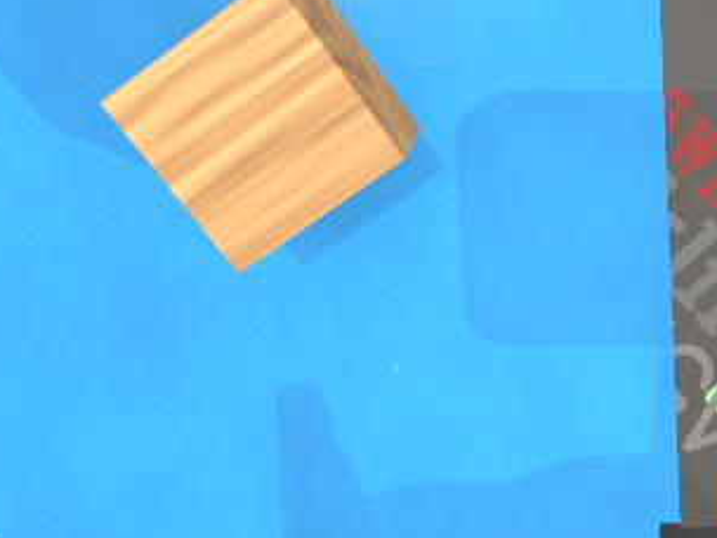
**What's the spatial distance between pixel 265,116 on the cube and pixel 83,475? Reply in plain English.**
A straight line from pixel 265,116 on the cube to pixel 83,475 would be 0.114 meters long.

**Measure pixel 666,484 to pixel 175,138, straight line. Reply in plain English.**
Pixel 666,484 and pixel 175,138 are 0.137 meters apart.

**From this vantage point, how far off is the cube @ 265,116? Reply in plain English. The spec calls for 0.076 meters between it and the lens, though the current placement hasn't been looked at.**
The z-distance from the camera to the cube @ 265,116 is 0.154 meters.

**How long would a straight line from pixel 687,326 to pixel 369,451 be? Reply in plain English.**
From pixel 687,326 to pixel 369,451 it is 0.08 meters.

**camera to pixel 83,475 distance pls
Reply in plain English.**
Pixel 83,475 is at a depth of 0.224 meters.

